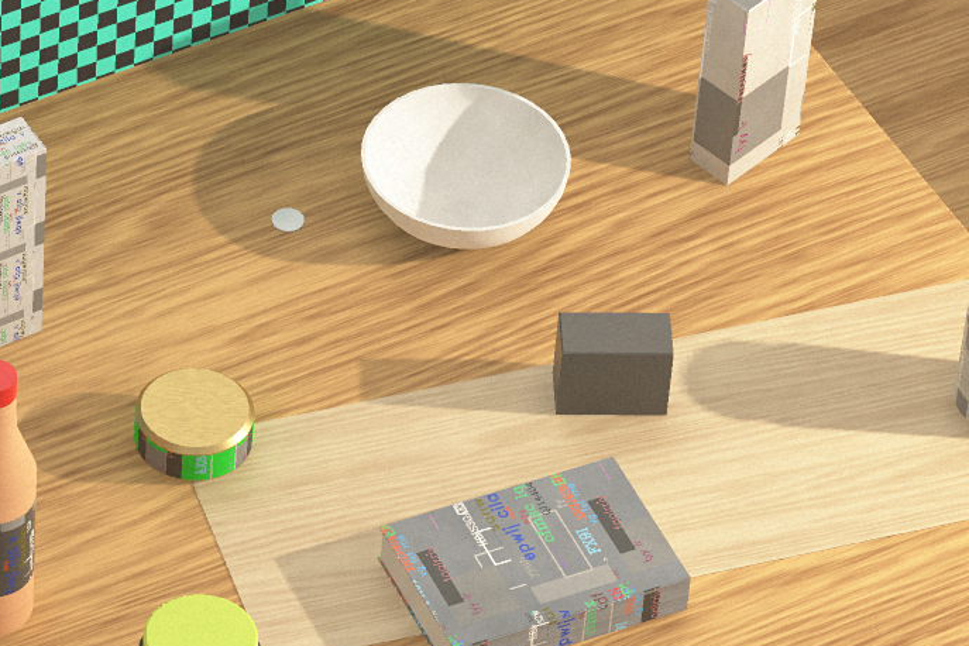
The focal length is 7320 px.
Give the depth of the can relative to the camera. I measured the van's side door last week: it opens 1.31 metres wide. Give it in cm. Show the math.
Actual size: about 8.4 cm
Opposite edges: (134, 424), (253, 424)
Size in pixels = 253 - 134 = 119 px
Depth = focal length * actual size / size in pixels = 7320 * 8.4 / 119 = 516.7 cm
